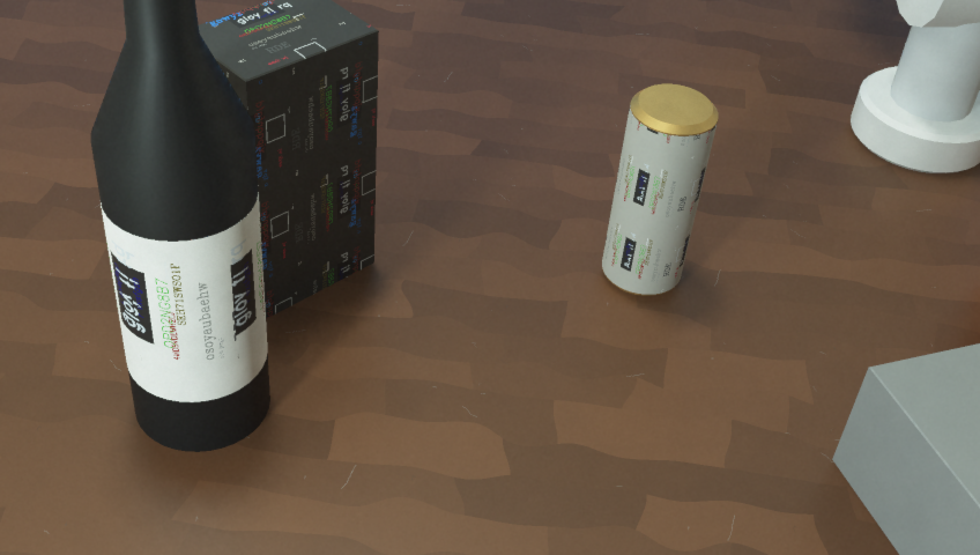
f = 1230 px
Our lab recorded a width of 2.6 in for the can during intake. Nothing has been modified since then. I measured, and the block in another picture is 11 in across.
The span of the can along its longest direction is 7.1 in.
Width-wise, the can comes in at 2.6 in.
